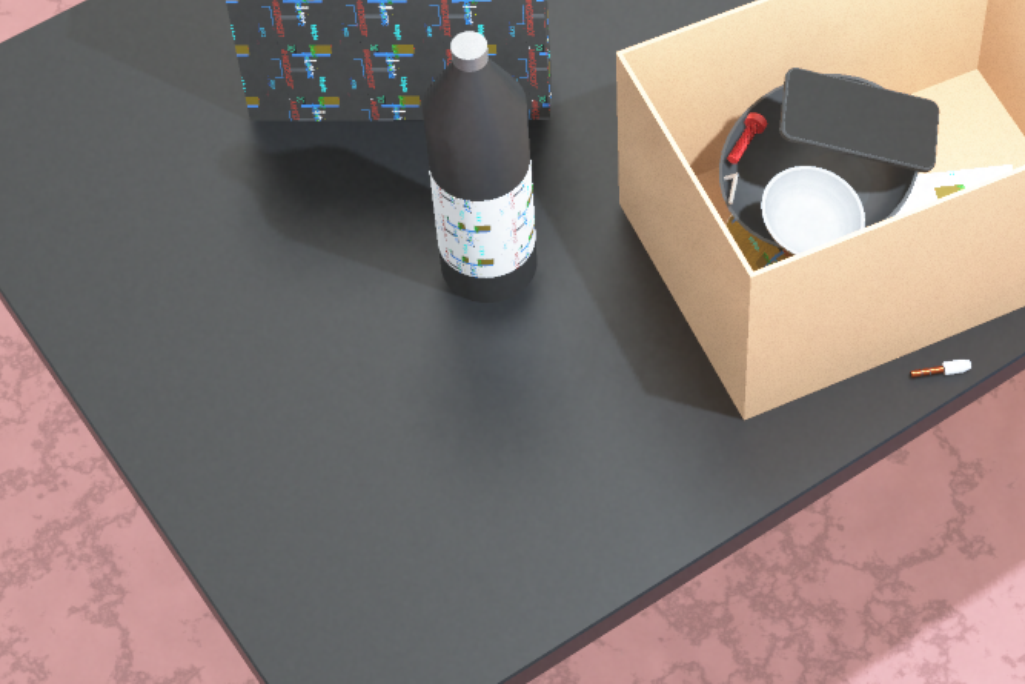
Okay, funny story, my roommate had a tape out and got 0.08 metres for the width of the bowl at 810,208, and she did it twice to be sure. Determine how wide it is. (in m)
0.08 metres
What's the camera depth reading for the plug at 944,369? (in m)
around 2.34 metres
